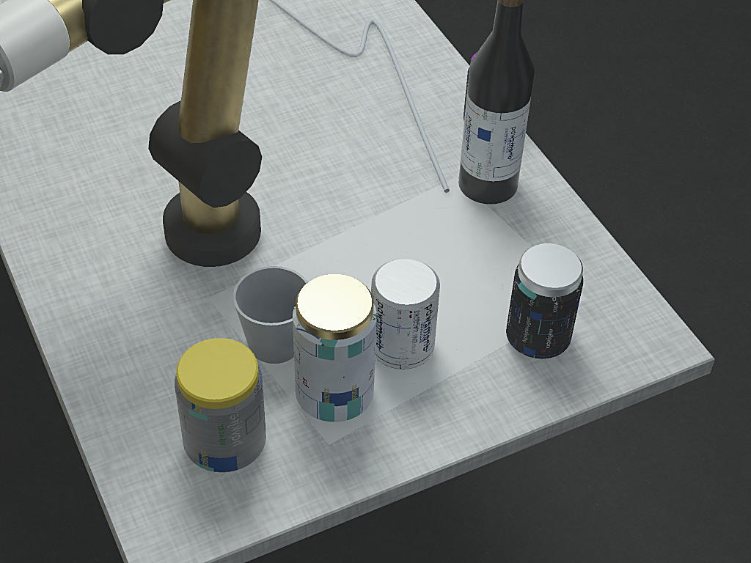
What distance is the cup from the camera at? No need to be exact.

5 ft.

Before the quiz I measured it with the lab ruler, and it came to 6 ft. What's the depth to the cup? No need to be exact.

6 ft.

